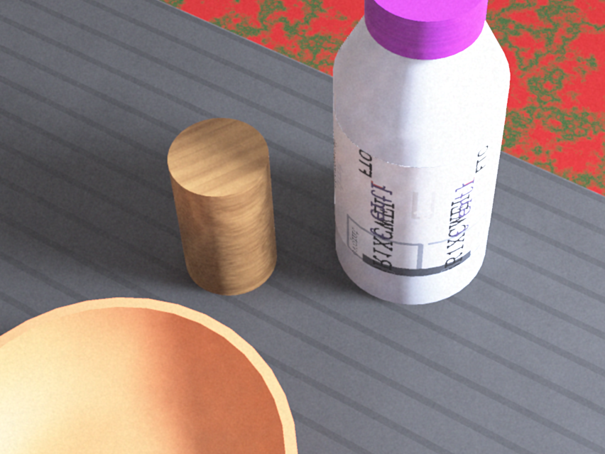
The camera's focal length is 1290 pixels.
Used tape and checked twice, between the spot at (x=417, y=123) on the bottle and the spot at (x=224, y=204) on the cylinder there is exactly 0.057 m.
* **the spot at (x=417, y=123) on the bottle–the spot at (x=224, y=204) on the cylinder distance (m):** 0.057
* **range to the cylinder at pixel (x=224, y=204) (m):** 0.323
